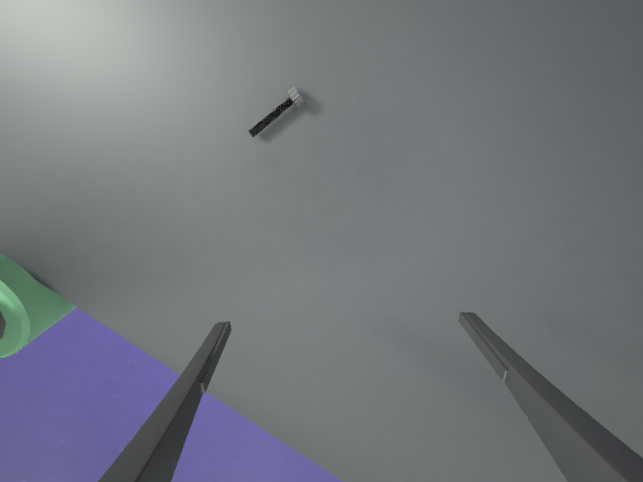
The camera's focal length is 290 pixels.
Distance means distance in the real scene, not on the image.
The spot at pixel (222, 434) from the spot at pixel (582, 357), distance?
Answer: About 137.6 centimeters
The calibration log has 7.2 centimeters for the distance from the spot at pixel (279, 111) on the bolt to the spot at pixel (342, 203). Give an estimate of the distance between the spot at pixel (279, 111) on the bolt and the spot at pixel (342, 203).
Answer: 7.2 centimeters
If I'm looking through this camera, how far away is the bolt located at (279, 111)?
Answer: About 17.3 centimeters
